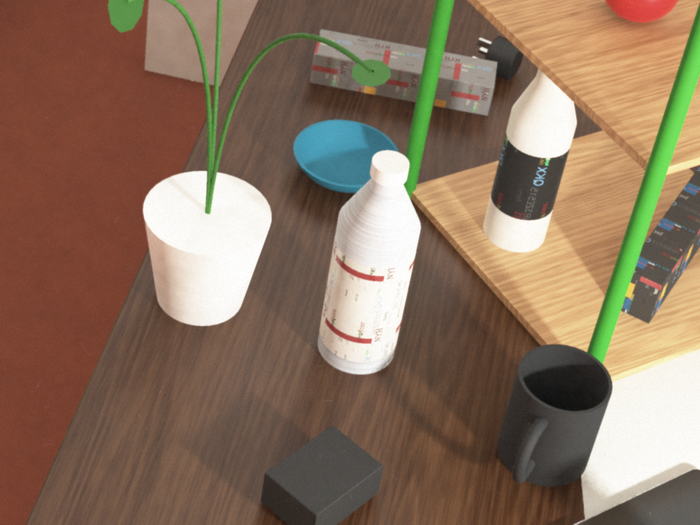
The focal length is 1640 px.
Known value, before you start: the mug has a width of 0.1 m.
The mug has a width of 0.1 m.
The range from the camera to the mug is 1.76 m.
